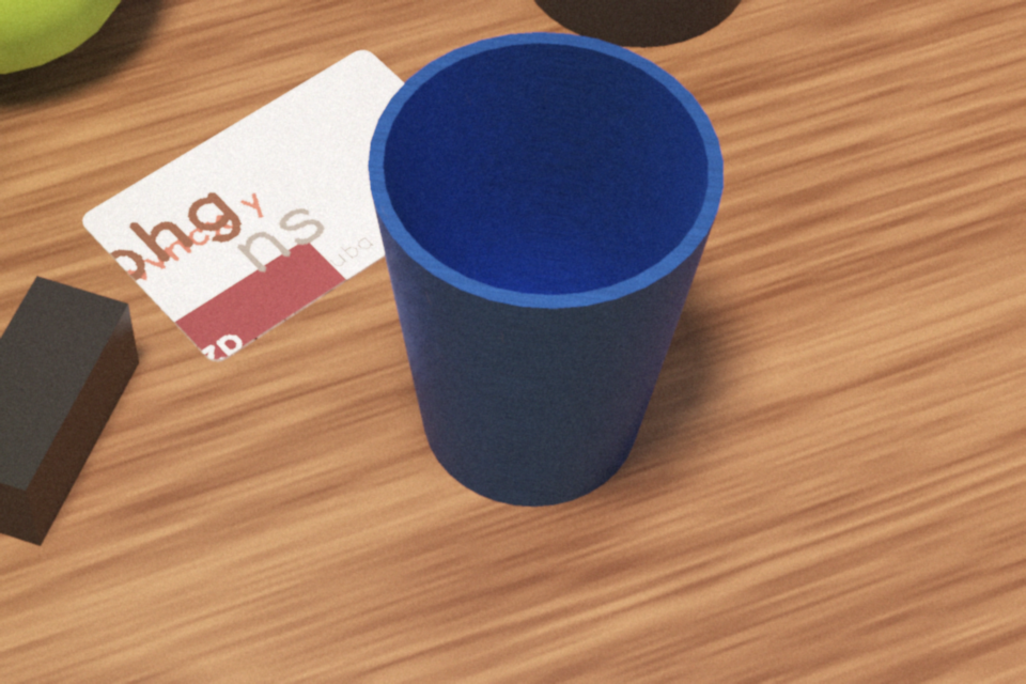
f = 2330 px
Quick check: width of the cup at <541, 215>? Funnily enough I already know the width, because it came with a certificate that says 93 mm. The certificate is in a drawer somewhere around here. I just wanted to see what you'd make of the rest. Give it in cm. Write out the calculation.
True size ≈ 9.3 cm, as given
There's nothing to calculate: the width is 9.3 cm.
